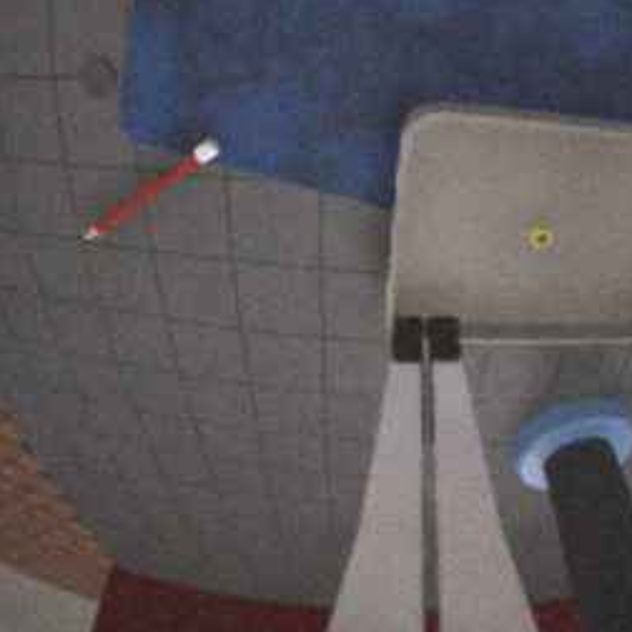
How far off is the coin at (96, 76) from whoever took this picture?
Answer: 21.5 cm.
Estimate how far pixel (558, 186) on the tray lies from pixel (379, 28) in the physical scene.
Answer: 11.3 cm.
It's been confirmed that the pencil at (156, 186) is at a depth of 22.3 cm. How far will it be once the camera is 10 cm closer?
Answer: 12.3 cm.
